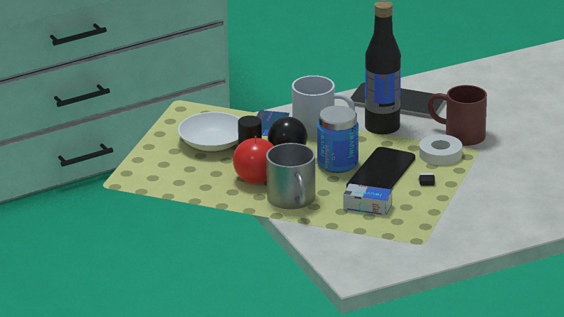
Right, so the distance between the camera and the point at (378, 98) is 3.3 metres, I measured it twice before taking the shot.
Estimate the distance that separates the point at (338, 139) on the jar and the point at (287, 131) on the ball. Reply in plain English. The segment joining the point at (338, 139) on the jar and the point at (287, 131) on the ball has a length of 0.08 metres.
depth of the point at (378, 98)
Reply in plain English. The point at (378, 98) sits 3.3 metres from the camera.
